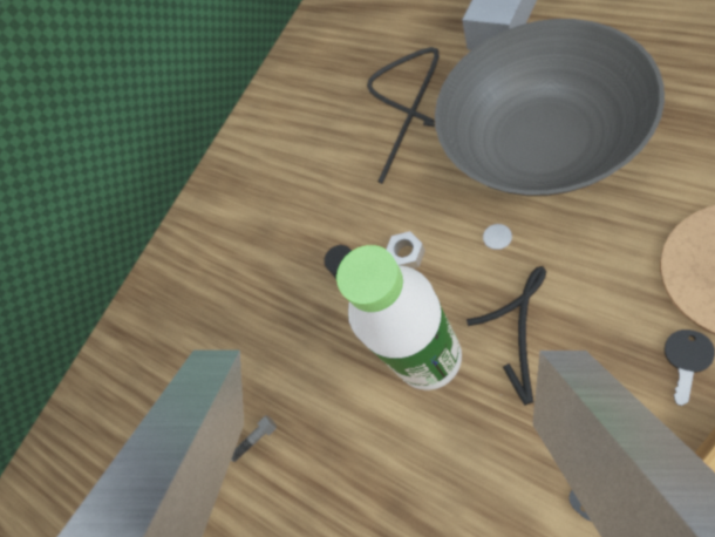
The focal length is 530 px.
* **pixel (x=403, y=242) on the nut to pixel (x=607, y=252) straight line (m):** 0.15
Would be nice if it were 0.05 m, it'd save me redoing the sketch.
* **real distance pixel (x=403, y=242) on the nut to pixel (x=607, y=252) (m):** 0.15
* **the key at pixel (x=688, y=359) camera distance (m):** 0.33
